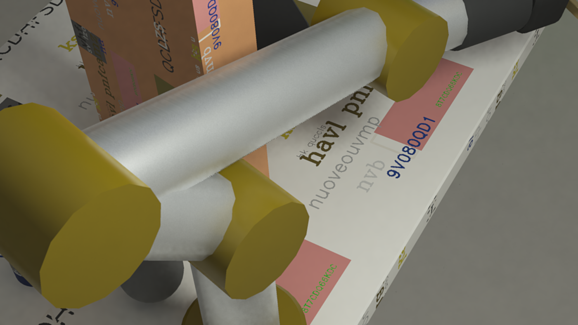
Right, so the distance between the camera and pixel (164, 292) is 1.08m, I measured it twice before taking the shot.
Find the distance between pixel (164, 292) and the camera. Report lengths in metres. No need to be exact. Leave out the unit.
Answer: 1.08
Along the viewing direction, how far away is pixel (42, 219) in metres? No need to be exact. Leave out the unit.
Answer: 0.63
